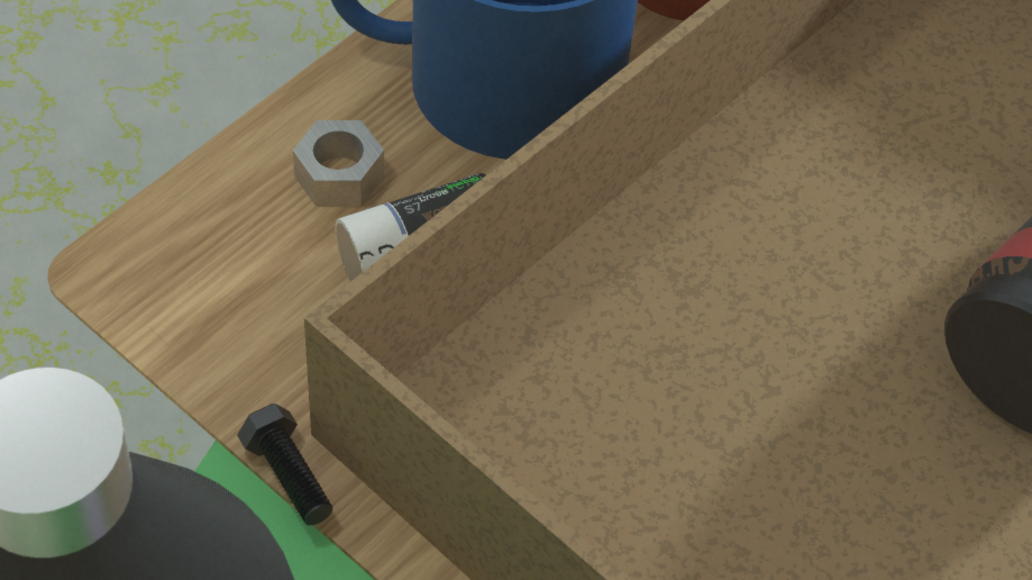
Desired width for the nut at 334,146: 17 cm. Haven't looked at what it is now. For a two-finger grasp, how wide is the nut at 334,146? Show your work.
Distance ≈ 74.7 cm
Endpoints: (294, 163), (383, 163)
Apparent size = 383 - 294 = 89 px
Focal length ≈ 1850 px
True size = distance · apparent size / focal length = 74.7 · 89 / 1850 = 3.6 cm
